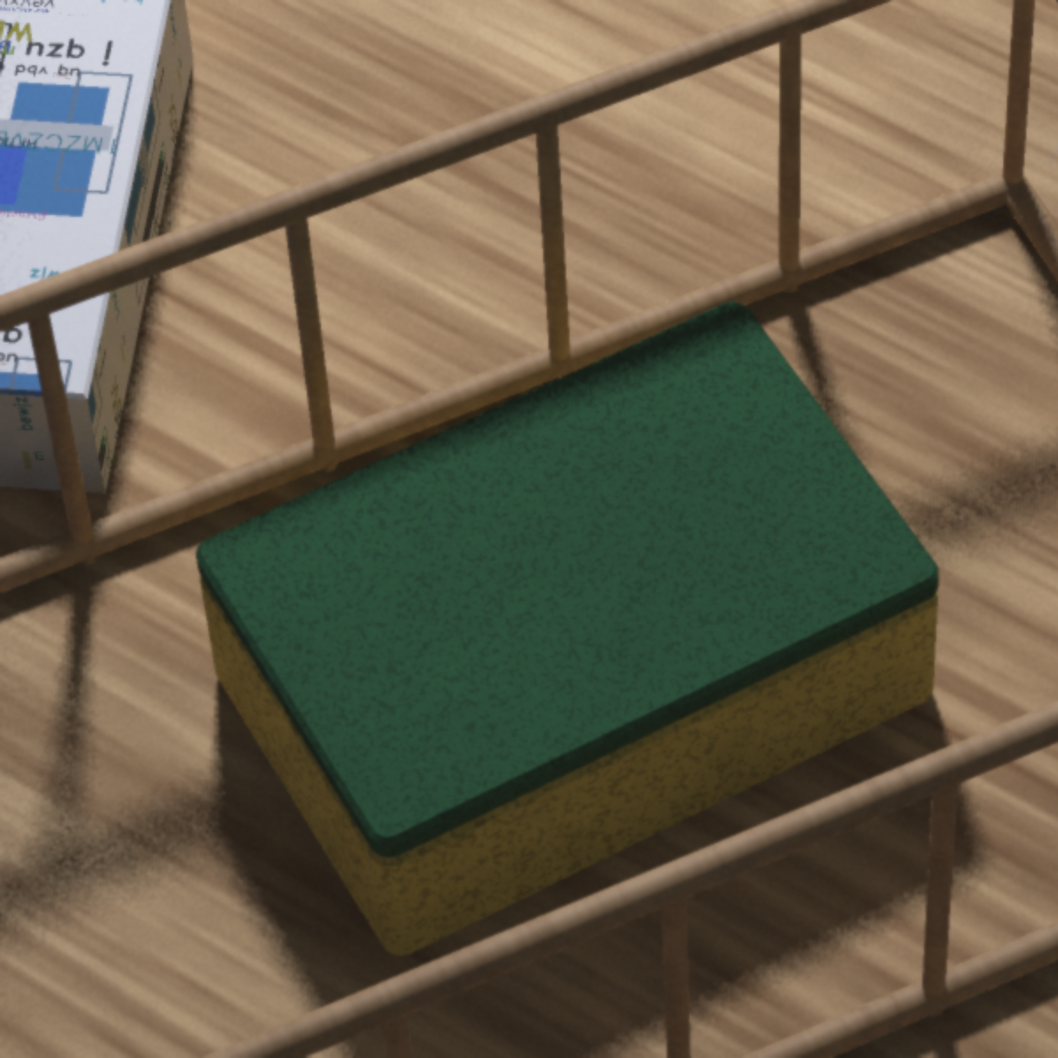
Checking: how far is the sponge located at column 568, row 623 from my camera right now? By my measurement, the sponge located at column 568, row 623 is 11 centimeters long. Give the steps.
True span ≈ 11.0 cm (given)
Opposite edges: (271, 764), (868, 471)
Span in the image = √((868 − 271)² + (764 − 471)²) = 665 px
Focal length ≈ 4770 px
Depth = focal length × true span ÷ span in the image = 4770 × 11.0 ÷ 665 = 78.9 cm
